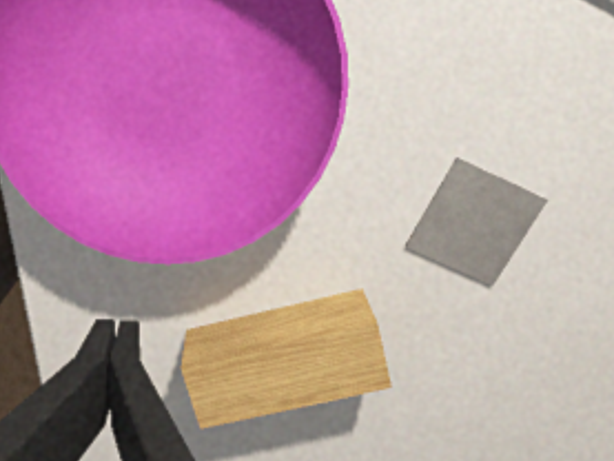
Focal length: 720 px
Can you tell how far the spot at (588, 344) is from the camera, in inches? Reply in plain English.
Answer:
Roughly 18 in from the viewpoint.
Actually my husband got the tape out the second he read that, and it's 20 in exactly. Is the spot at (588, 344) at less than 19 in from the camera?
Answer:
No
